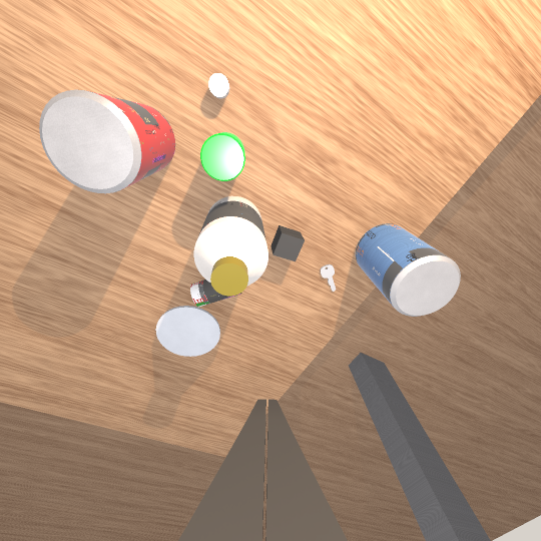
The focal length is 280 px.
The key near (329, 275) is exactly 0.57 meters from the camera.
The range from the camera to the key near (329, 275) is 0.57 meters.
